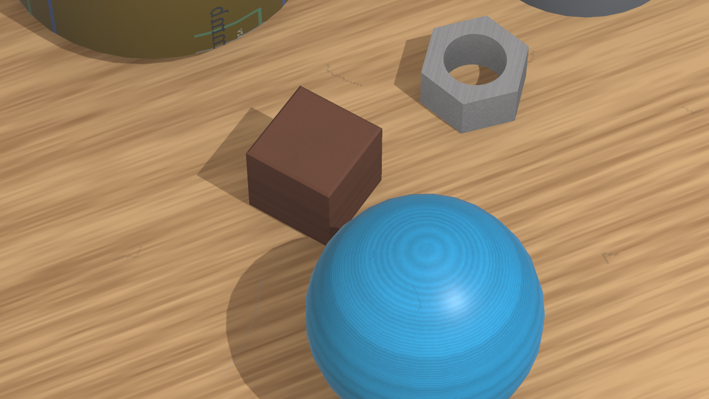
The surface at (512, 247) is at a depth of 0.57 meters.
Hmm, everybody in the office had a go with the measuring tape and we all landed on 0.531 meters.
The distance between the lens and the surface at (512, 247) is 0.531 meters.
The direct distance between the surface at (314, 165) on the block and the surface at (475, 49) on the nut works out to 0.063 meters.
